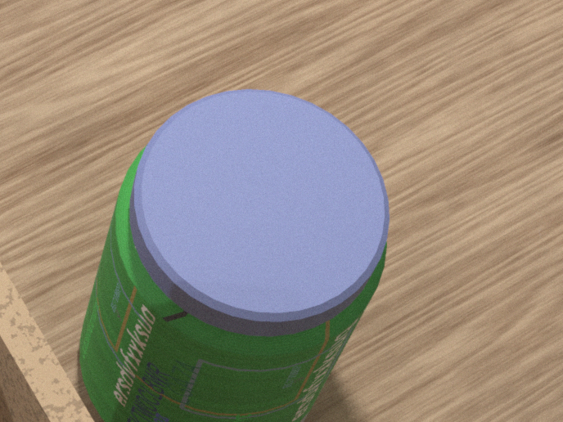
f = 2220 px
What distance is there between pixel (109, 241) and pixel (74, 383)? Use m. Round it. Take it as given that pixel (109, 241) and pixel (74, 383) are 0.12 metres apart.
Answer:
0.12 metres
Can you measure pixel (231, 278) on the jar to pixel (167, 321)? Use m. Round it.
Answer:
0.03 metres
